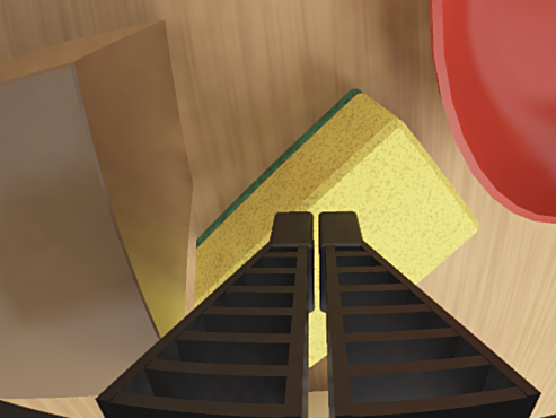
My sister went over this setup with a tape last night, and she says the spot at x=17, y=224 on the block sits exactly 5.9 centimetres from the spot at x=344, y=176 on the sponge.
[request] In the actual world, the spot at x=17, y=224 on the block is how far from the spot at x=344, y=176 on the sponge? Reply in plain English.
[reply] The Euclidean distance from the spot at x=17, y=224 on the block to the spot at x=344, y=176 on the sponge measures 5.9 centimetres.
